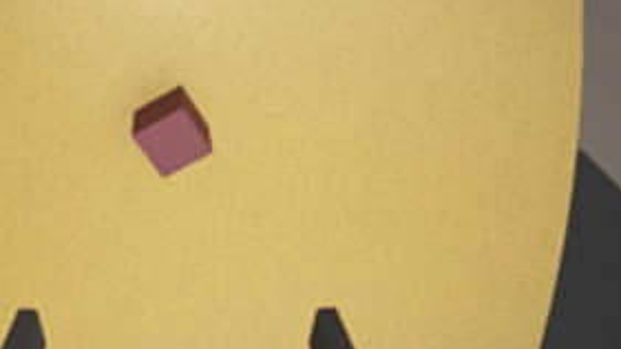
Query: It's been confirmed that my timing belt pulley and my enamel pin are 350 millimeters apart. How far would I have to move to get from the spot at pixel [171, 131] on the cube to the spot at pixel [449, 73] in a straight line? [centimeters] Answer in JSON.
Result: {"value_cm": 13.8}
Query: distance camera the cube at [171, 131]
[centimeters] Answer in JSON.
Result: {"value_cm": 21}
